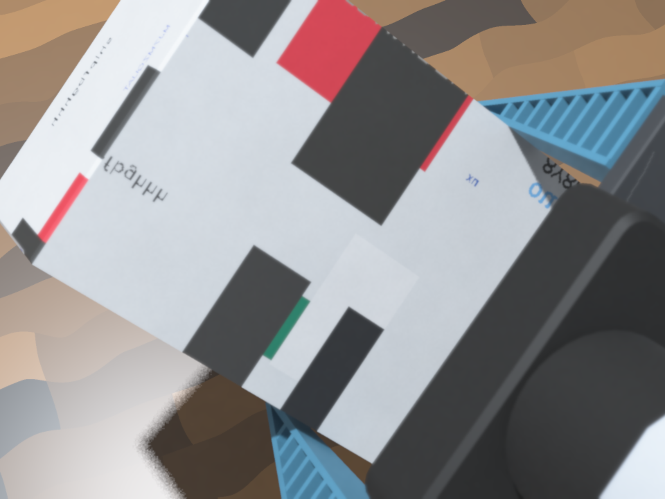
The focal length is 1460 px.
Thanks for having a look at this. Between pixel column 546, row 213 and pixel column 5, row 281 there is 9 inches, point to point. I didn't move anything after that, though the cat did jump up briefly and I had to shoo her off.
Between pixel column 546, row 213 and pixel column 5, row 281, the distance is 9 inches.
